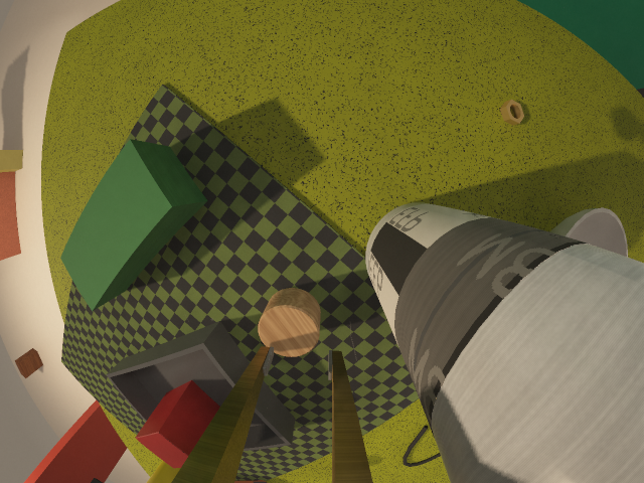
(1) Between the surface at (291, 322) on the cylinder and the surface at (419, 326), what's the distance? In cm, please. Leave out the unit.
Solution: 9.4
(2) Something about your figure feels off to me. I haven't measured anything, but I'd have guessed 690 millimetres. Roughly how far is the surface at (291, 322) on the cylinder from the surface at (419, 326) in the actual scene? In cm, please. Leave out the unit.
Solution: 9.4
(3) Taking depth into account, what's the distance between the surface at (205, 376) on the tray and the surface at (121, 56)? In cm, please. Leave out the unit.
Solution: 28.8
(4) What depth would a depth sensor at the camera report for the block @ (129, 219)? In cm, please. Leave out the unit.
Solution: 11.7
